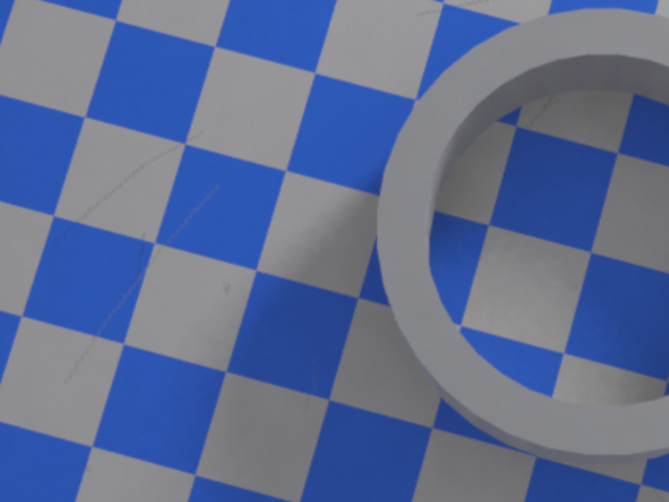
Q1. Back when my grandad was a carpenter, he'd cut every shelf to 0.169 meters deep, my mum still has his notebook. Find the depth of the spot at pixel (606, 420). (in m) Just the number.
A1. 0.328

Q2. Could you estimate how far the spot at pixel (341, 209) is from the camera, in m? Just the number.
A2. 0.368

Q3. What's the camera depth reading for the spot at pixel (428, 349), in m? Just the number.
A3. 0.335

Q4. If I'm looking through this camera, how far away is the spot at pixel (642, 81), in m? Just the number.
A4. 0.358

